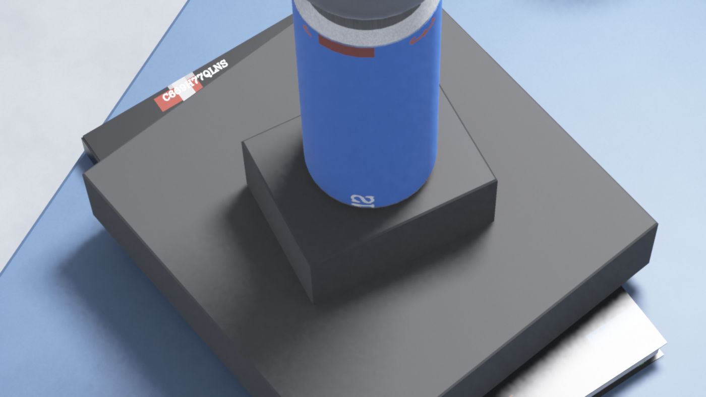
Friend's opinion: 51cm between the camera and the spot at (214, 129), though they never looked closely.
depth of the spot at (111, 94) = 181.2cm
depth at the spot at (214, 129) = 94.8cm
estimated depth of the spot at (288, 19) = 101.9cm
